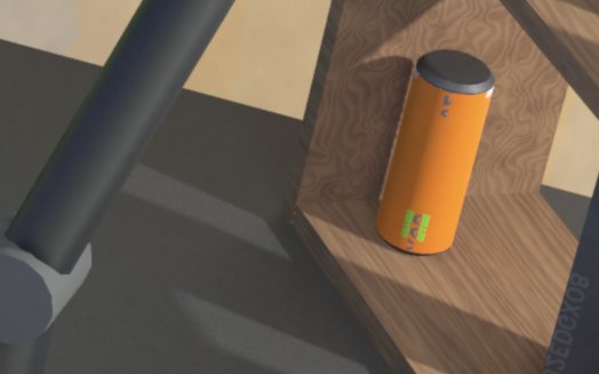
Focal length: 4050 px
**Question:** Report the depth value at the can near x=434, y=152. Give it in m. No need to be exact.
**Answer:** 2.7

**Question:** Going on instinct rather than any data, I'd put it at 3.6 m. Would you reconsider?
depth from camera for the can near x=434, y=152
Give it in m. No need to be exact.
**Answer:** 2.7

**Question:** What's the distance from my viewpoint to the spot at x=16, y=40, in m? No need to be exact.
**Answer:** 3.2

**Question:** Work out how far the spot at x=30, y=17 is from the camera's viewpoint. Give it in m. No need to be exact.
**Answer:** 3.2

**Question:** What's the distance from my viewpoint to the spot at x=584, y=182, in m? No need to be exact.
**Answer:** 3.1

